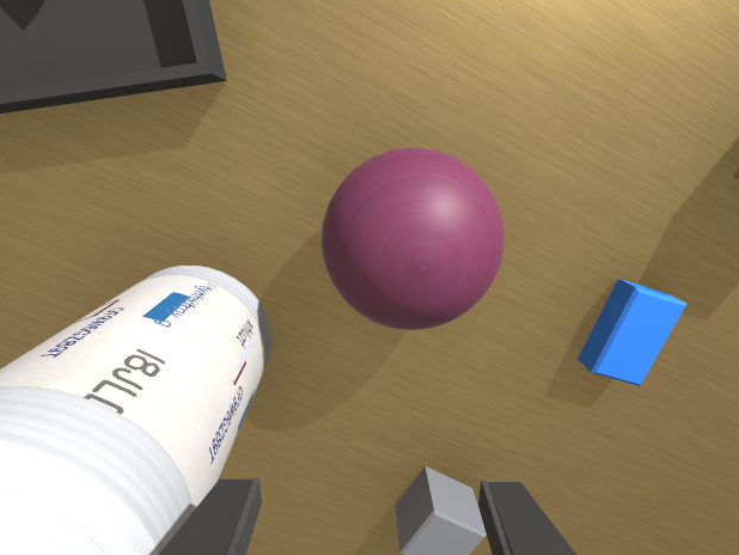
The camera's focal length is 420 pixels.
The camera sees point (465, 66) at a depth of 16.3 cm.
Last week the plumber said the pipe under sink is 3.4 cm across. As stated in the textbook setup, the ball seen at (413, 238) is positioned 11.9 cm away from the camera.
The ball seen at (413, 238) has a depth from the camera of 11.9 cm.
